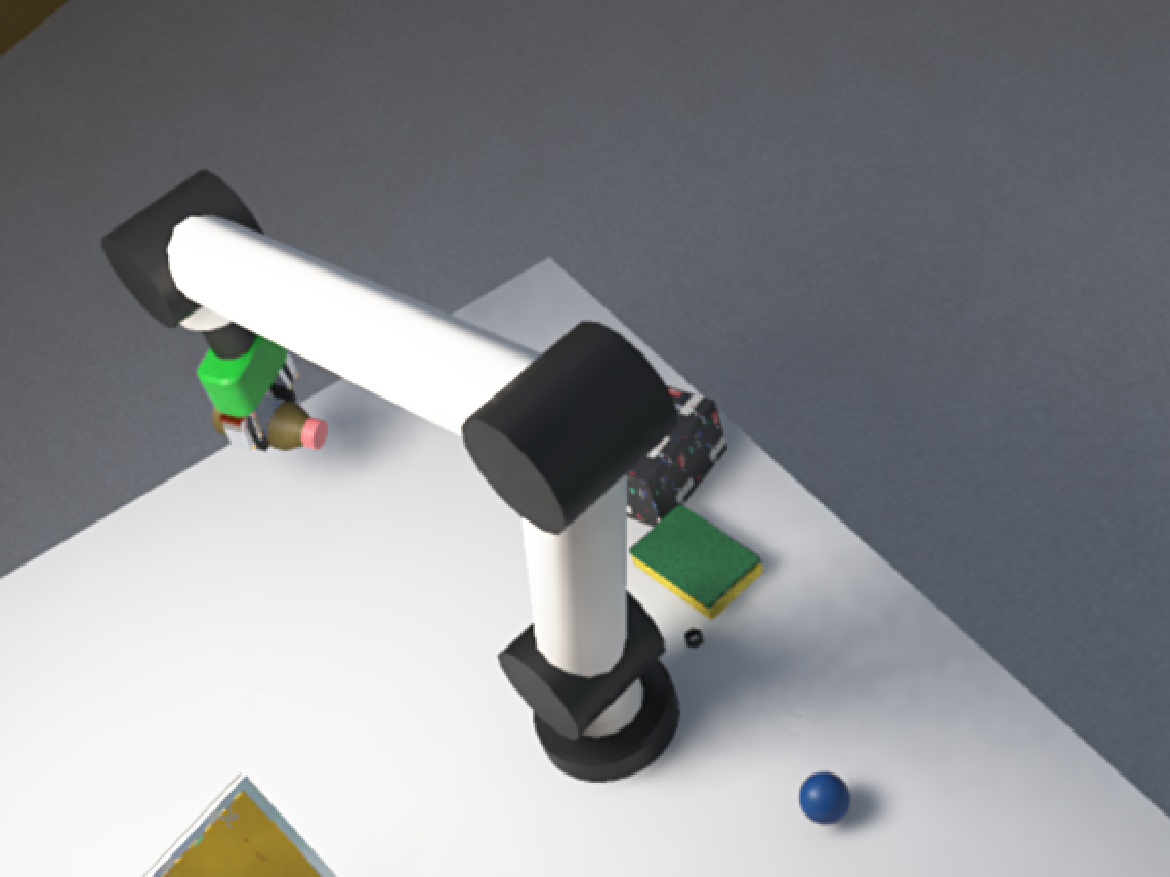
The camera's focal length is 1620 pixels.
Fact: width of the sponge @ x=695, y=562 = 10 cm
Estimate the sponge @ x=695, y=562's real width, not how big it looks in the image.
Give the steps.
Real size = 10.0 cm, as given
There's nothing to calculate: the width is 10.0 cm.
